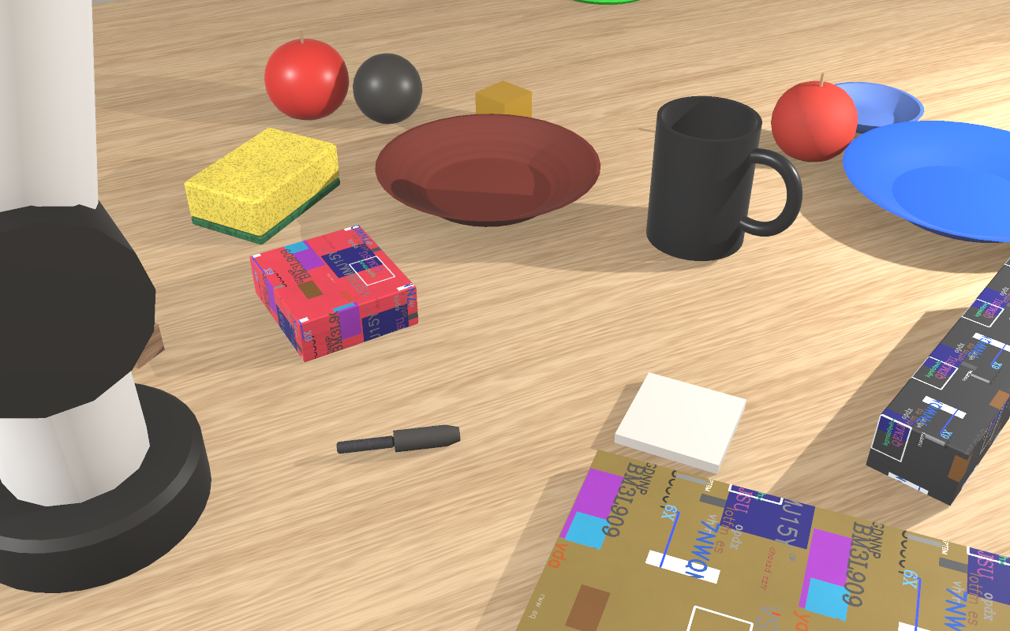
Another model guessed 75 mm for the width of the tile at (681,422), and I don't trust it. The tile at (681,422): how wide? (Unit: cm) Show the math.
Distance from the camera ≈ 56.0 cm
Edges: (631, 405), (733, 437)
Span in pixels = √((733 − 631)² + (437 − 405)²) = 107 px
Focal length ≈ 1040 px
True span = distance from the camera × span in pixels ÷ focal length = 56.0 × 107 ÷ 1040 = 5.8 cm
